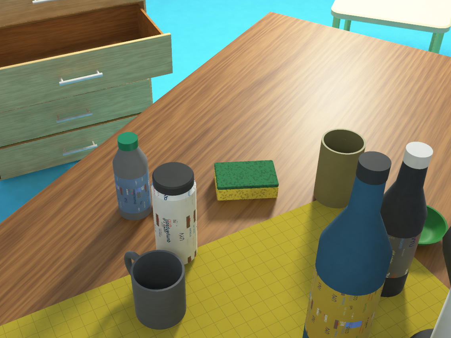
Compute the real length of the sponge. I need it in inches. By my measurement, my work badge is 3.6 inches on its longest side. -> Along its longest axis, the sponge measures 4 inches.
